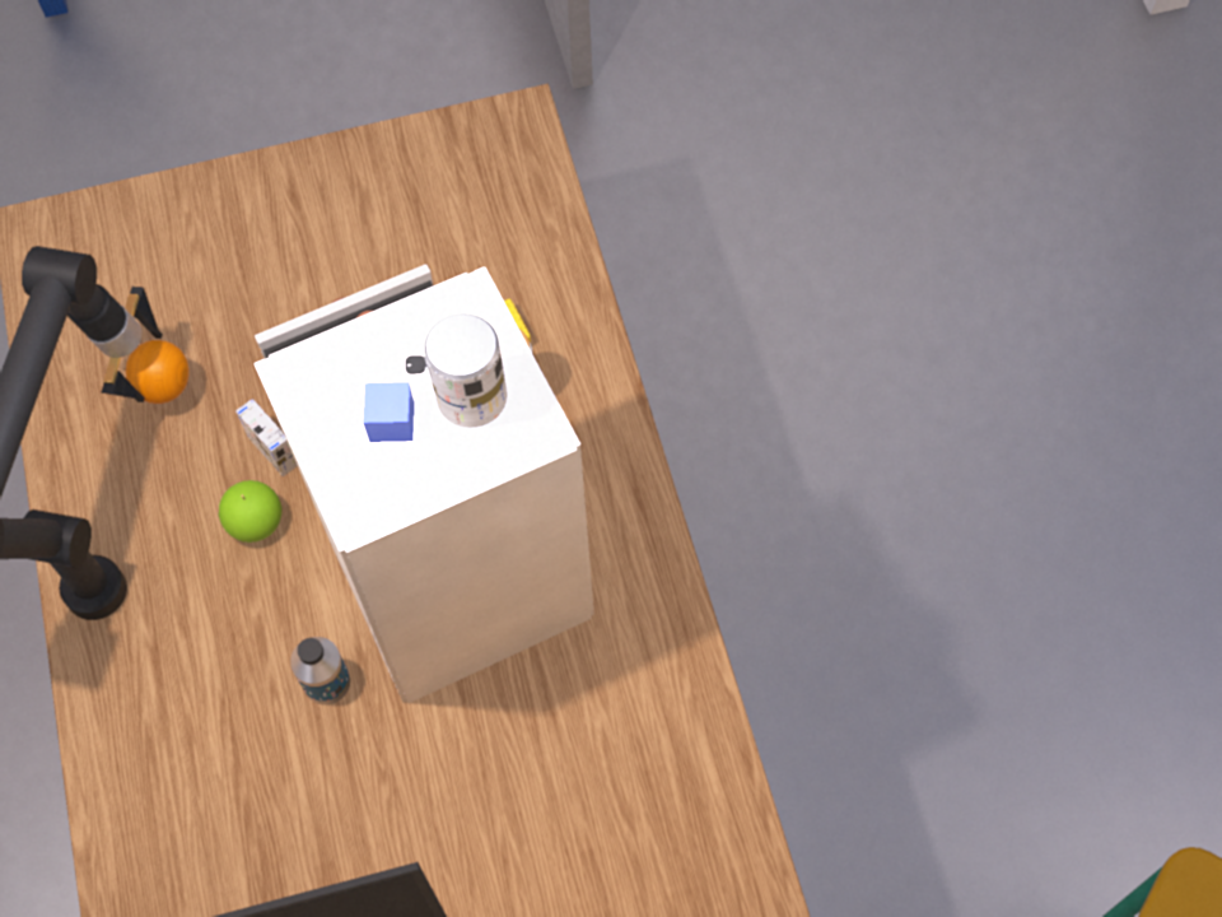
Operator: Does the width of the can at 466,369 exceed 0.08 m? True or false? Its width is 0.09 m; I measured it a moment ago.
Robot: true
